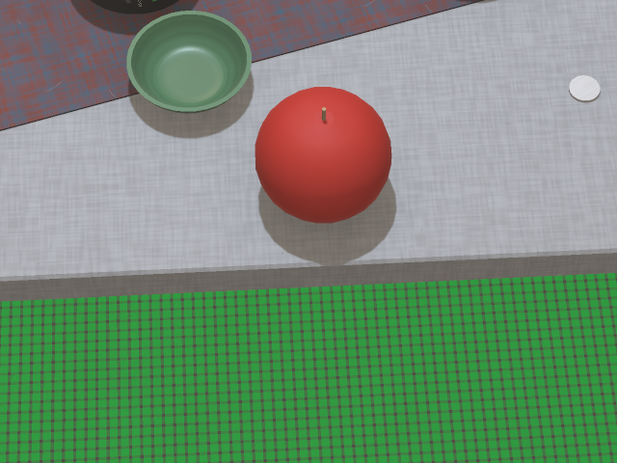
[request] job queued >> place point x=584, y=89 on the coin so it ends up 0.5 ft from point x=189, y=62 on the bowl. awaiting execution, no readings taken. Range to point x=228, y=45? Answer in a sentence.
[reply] The scene depth at point x=228, y=45 is 4.3 ft.
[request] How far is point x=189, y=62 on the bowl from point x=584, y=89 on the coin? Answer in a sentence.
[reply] A straight line from point x=189, y=62 on the bowl to point x=584, y=89 on the coin would be 0.8 ft long.
